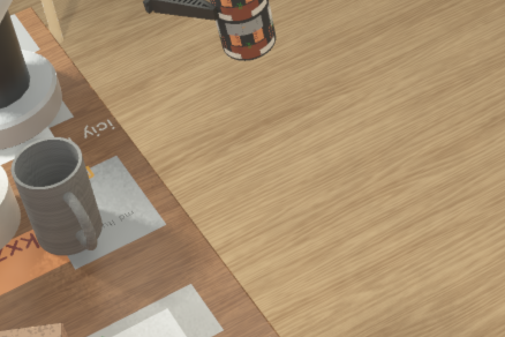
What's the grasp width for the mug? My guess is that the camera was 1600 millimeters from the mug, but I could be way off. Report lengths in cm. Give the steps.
Distance ≈ 86.8 cm
Endpoints: (25, 207), (91, 187)
Apparent size = sqrt((91 - 25)^2 + (207 - 187)^2) = 69 px
Focal length ≈ 940 px
Physical size = distance * apparent size / focal length = 86.8 * 69 / 940 = 6.4 cm
